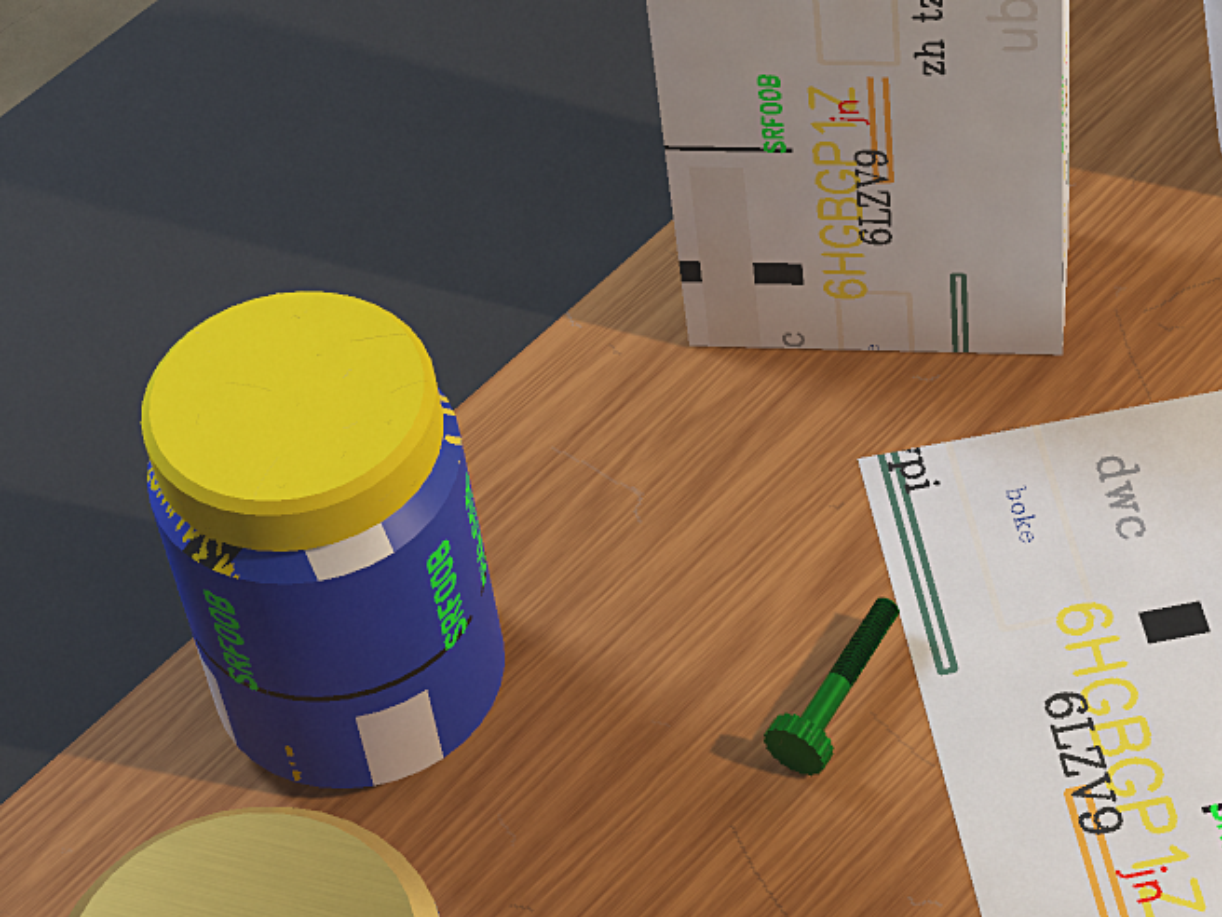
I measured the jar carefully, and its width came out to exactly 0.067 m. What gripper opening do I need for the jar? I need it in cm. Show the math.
True span: about 6.7 cm (as stated)
So the width is 6.7 cm.
